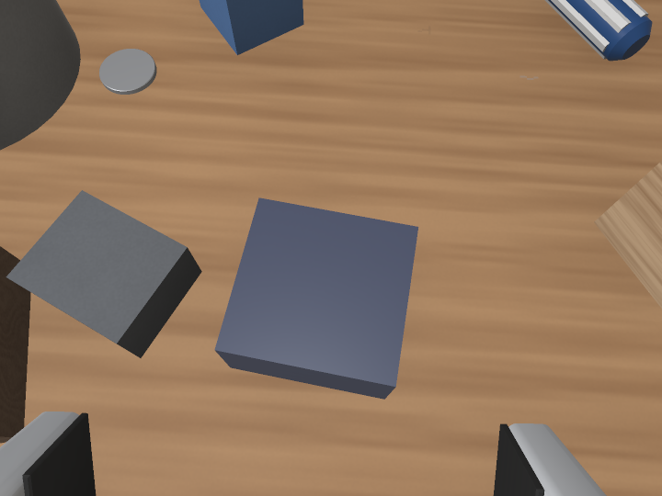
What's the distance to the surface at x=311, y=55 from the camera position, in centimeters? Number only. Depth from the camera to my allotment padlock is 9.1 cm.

17.2

